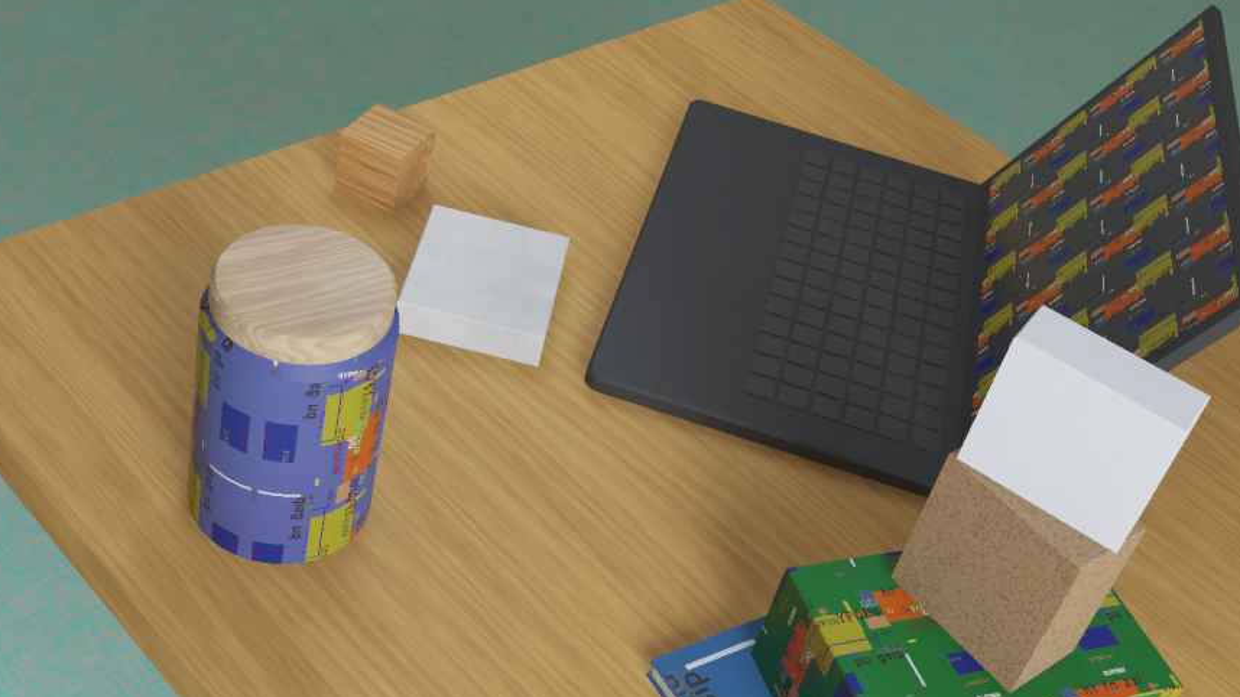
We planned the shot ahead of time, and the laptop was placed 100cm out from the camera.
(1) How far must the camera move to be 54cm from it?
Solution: 46cm
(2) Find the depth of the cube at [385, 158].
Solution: 93.7cm
